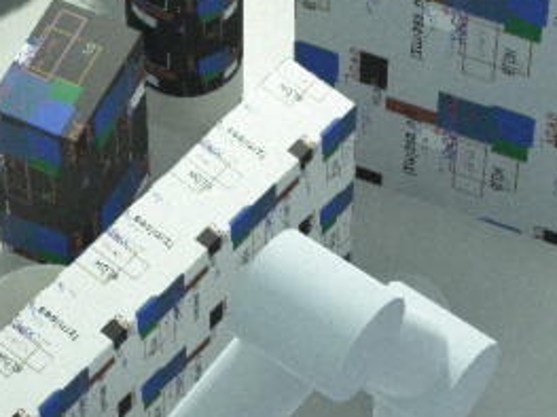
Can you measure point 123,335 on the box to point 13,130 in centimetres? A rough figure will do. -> 21 centimetres
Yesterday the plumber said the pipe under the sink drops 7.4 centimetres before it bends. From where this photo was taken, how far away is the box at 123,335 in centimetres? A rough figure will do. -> 208 centimetres
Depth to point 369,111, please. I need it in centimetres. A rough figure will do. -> 232 centimetres
